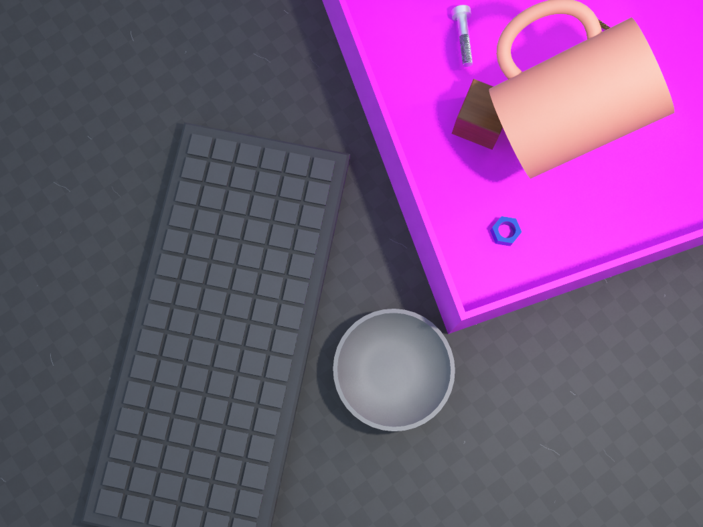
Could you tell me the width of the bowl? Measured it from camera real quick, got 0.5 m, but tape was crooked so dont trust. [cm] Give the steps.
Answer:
Depth ≈ 57.0 cm
Endpoints: (350, 326), (436, 413)
Size in pixels = √((436 − 350)² + (413 − 326)²) = 122 px
Focal length ≈ 810 px
Physical size = depth × size in pixels ÷ focal length = 57.0 × 122 ÷ 810 = 8.6 cm
